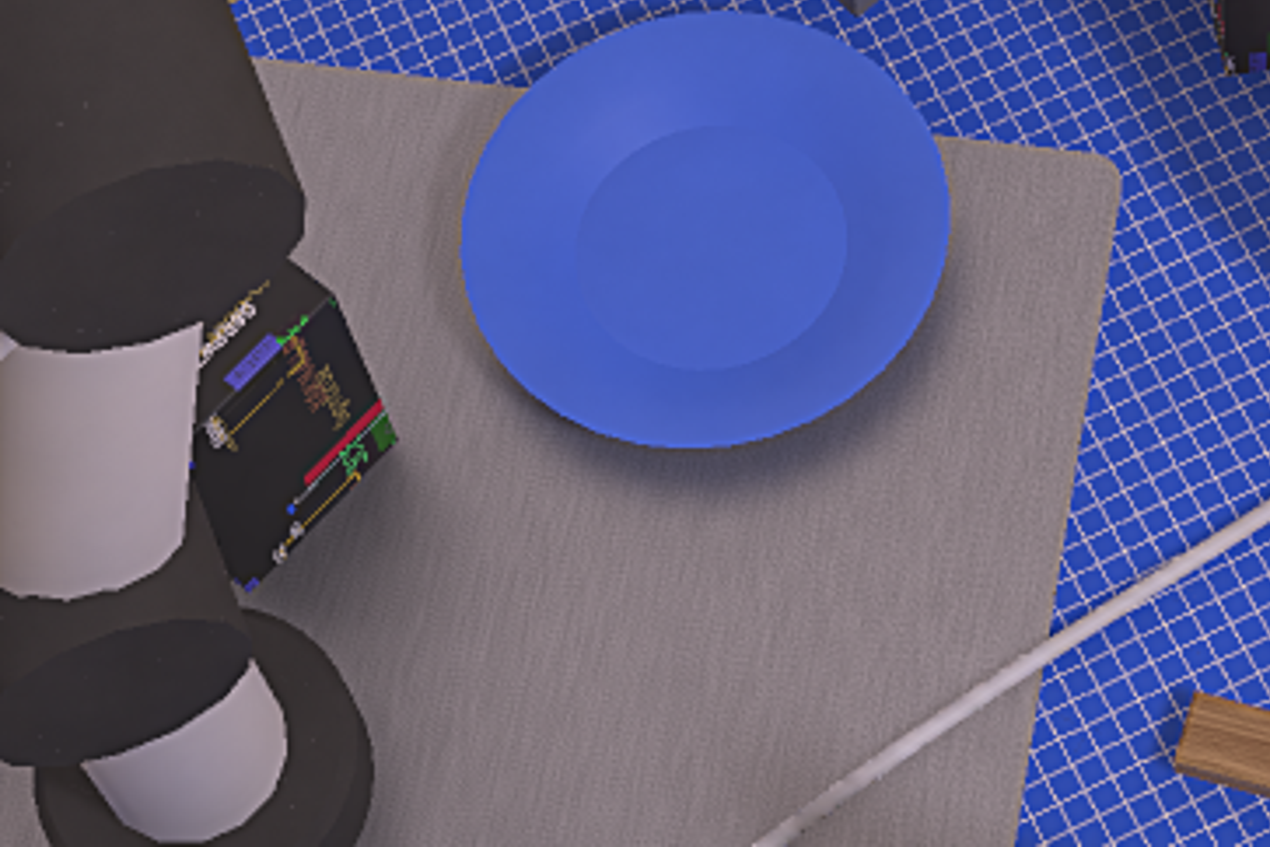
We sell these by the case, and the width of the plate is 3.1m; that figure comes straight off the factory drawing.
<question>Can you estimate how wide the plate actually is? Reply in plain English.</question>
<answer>It looks closer to 0.16m, so I'd double-check that 3.1m.</answer>
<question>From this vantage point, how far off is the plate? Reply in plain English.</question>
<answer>Roughly 1.38m.</answer>
